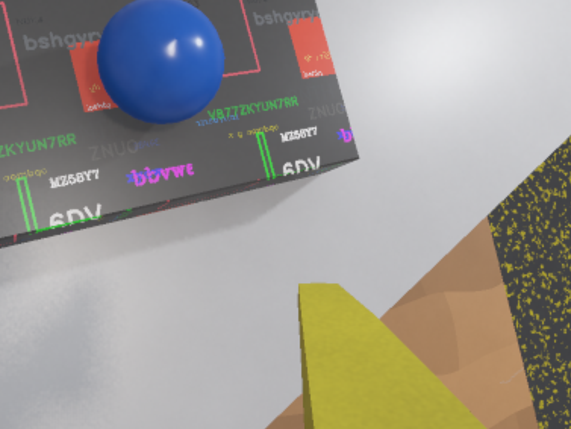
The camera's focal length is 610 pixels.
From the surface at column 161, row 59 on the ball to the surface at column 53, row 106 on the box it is 4.7 centimeters.
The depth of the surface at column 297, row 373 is 25.3 centimeters.
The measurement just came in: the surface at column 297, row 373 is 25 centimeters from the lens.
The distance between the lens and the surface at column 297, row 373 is 25 centimeters.
